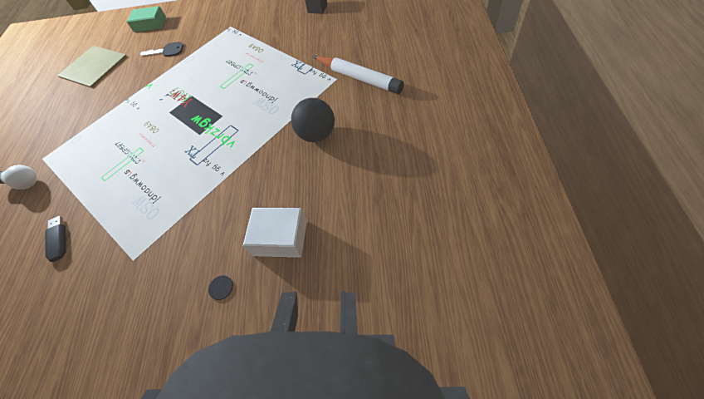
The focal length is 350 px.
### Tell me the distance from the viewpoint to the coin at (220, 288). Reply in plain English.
The camera is separated from the coin at (220, 288) by 0.308 m.

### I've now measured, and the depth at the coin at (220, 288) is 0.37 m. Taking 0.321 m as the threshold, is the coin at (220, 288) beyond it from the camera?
yes

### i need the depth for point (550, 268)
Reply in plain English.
The camera sees point (550, 268) at a depth of 0.346 m.

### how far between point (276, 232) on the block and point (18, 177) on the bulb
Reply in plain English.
Measured point to point, point (276, 232) on the block and point (18, 177) on the bulb are 0.367 m apart.

